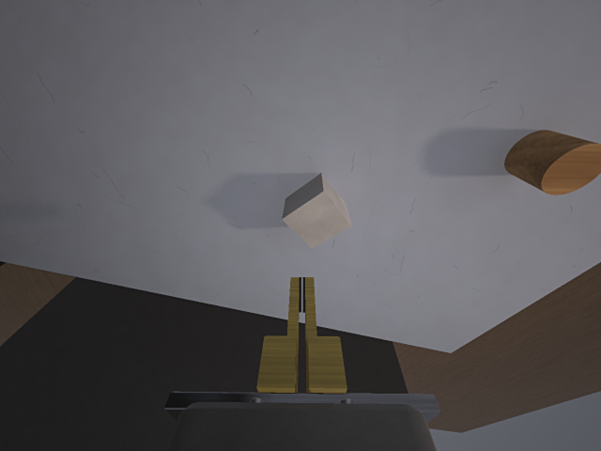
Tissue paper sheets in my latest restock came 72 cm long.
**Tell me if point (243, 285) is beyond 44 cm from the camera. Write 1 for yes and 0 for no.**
0

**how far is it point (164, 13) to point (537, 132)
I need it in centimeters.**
30 cm

